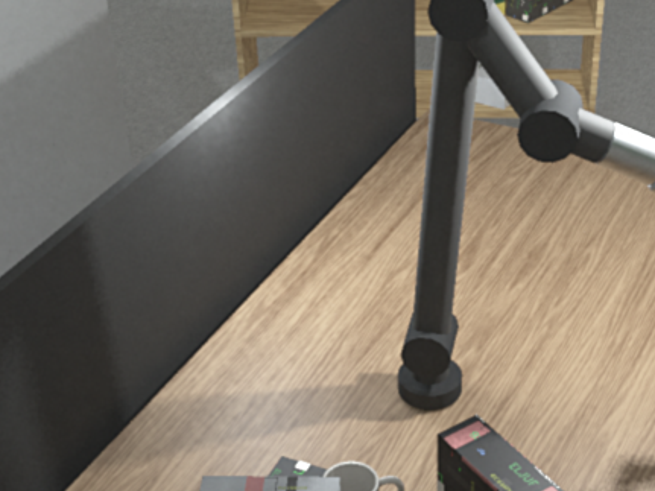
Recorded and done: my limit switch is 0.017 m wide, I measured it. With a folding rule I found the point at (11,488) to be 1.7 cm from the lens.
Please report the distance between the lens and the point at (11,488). That 1.7 cm doesn't fit this picture. I'd estimate 1.7 m.
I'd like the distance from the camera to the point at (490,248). 2.2 m
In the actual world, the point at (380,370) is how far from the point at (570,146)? 0.5 m
